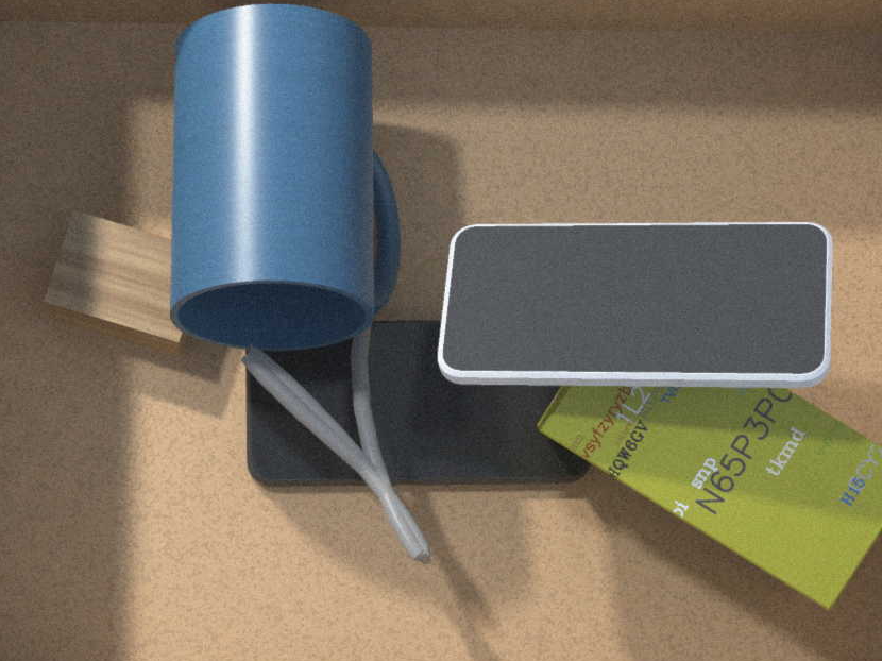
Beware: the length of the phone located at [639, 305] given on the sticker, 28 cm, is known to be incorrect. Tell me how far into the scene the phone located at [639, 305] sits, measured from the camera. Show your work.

Real size ~ 14.1 cm
Edges: (443, 304), (830, 304)
Size in the image = 830 - 443 = 387 px
Focal length ~ 2380 px
Depth = focal length * real size / size in the image = 2380 * 14.1 / 387 = 86.7 cm
